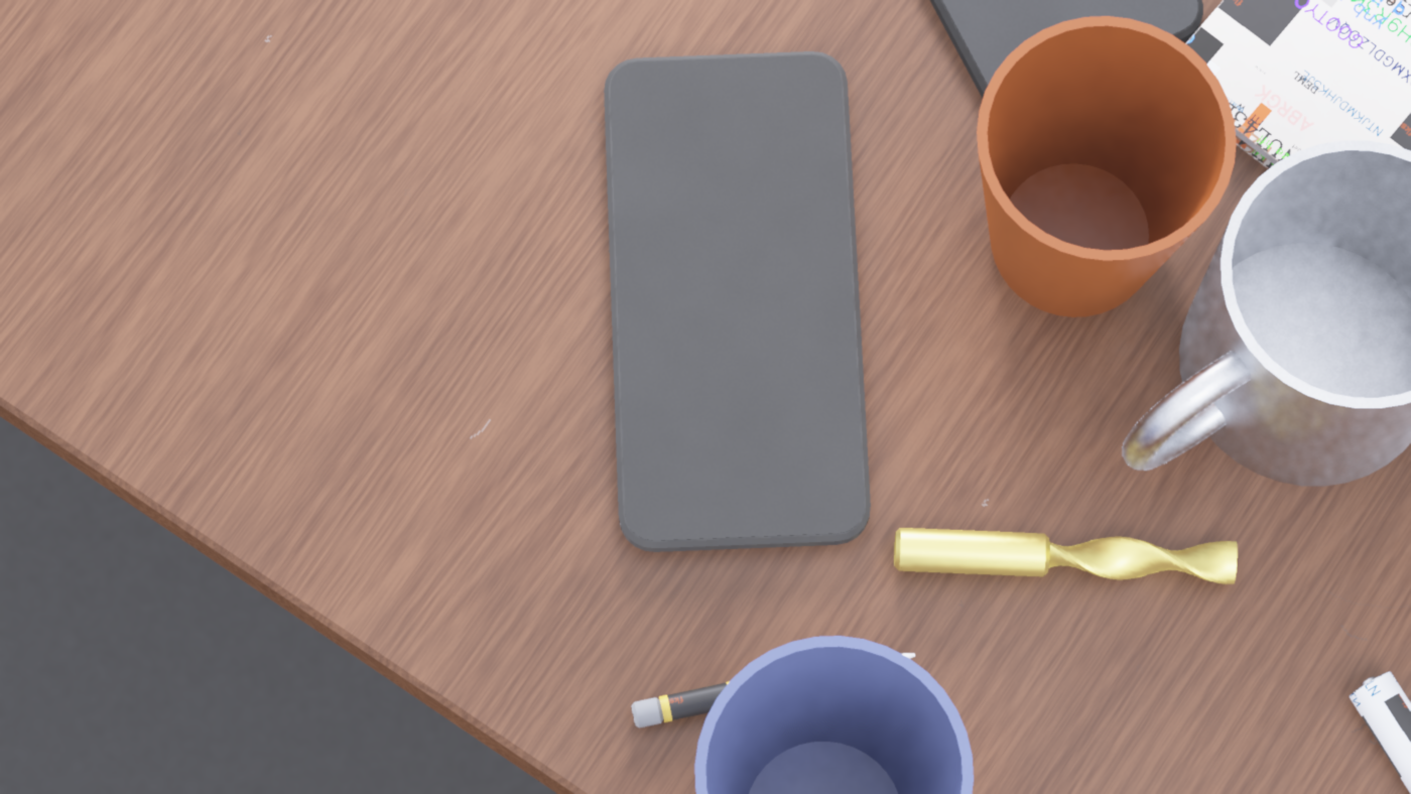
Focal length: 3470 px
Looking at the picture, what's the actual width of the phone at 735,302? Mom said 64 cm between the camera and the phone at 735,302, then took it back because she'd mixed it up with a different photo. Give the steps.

Distance from the camera ≈ 106.2 cm
Endpoints: (612, 306), (859, 296)
Size in pixels = √((859 - 612)² + (306 - 296)²) = 247 px
True size = distance from the camera × size in pixels / focal length = 106.2 × 247 / 3470 = 7.6 cm
